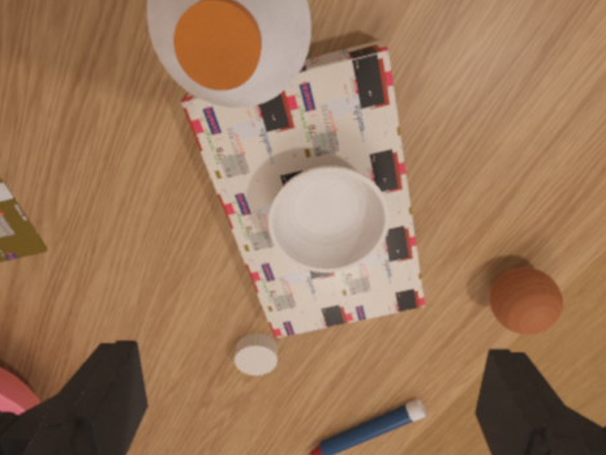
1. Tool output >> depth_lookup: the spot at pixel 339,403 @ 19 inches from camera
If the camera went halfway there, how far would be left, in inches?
9.5 inches
